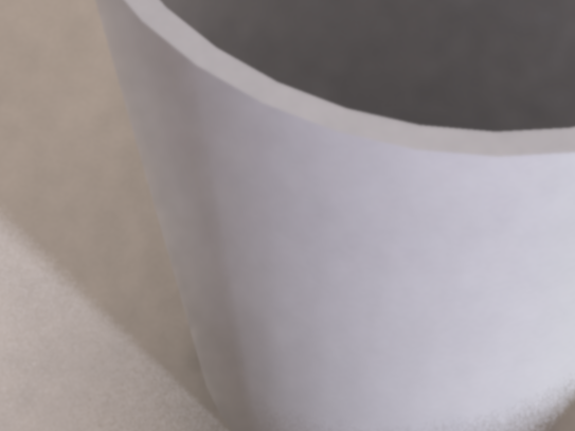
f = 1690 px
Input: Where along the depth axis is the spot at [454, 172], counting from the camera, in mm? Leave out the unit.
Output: 165
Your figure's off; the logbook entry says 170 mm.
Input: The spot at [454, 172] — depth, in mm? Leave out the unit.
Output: 170
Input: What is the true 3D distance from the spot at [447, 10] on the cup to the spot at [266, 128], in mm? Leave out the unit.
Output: 102
